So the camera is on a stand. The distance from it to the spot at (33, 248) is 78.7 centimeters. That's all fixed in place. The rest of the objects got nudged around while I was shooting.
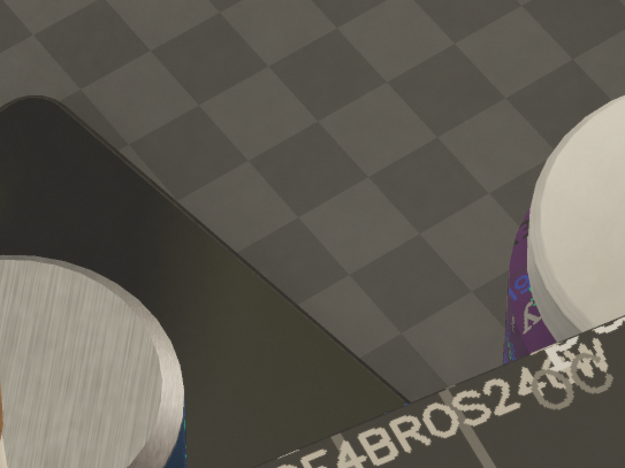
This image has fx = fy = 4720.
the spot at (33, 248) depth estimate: 78.7 centimeters
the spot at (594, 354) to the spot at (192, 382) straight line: 16.5 centimeters
